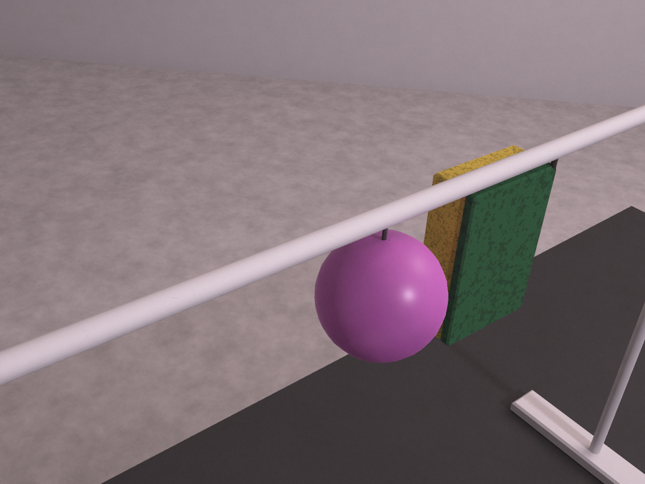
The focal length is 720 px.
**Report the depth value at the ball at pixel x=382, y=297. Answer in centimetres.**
28 cm

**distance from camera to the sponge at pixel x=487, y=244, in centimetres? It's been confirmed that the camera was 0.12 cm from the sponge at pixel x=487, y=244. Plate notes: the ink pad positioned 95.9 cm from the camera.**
I think there's been a mix-up: it looks like 34.6 cm, not 0.12 cm.

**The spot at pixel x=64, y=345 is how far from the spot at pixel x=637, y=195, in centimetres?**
234.8 cm

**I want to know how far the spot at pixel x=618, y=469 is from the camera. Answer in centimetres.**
61.5 cm

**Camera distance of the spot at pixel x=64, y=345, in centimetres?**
21.3 cm

